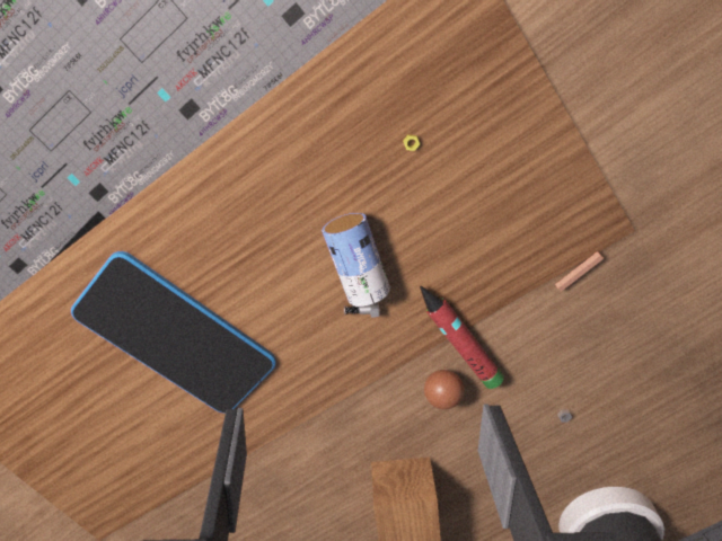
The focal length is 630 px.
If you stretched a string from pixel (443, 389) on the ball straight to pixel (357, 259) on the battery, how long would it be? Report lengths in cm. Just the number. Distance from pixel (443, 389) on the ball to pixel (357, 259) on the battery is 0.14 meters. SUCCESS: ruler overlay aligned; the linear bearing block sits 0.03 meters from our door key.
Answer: 14
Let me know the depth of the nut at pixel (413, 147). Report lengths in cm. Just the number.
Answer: 44.8
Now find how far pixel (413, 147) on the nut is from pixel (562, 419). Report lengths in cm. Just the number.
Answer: 28.4
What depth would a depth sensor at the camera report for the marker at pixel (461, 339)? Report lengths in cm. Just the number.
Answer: 50.6
